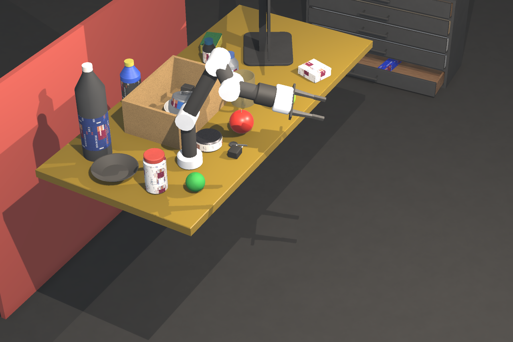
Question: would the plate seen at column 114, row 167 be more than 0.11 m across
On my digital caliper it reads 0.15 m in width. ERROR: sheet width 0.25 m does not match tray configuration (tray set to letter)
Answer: Yes

